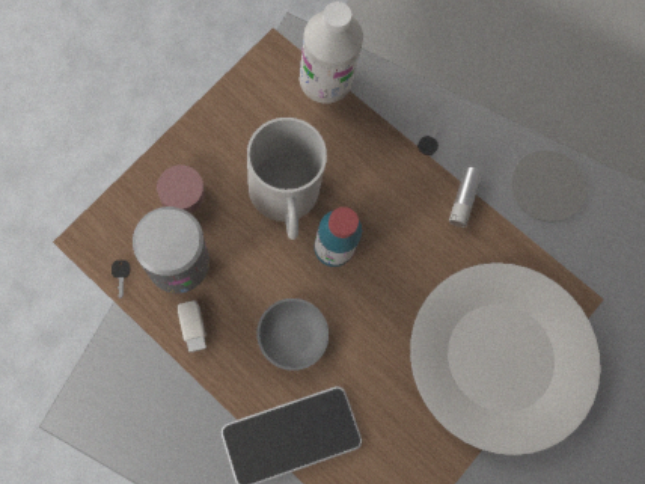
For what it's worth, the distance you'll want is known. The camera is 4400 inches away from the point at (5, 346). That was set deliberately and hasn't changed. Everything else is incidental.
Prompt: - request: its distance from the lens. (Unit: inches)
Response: Roughly 59.1 inches. The 4400 inches figure must have the wrong number or unit.

